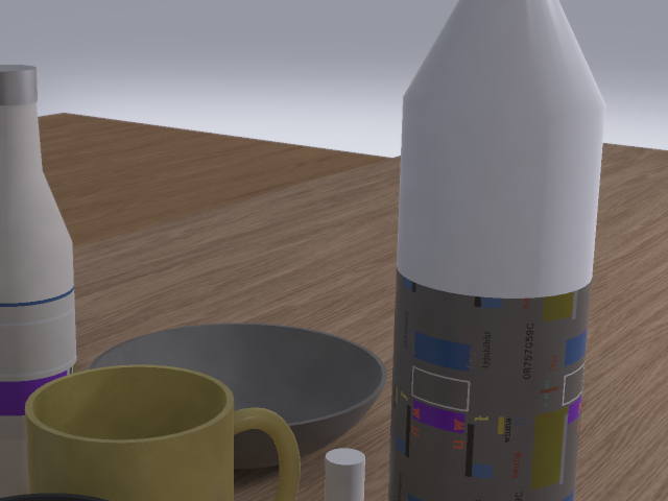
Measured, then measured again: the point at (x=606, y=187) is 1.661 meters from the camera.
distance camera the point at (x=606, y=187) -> 1.661 meters
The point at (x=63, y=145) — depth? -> 6.364 meters
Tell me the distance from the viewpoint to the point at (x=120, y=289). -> 1.151 meters
